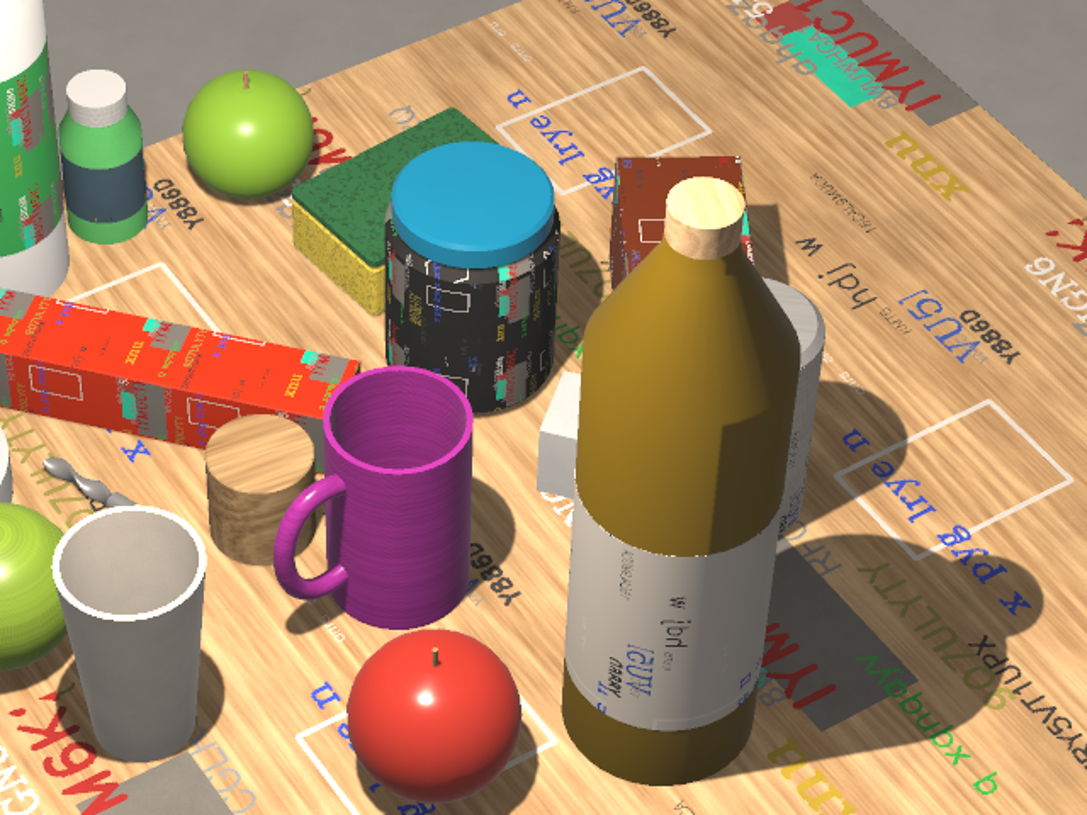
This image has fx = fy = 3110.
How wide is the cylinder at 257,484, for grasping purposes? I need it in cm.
approx. 4 cm
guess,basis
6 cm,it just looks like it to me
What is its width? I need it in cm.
approx. 4 cm
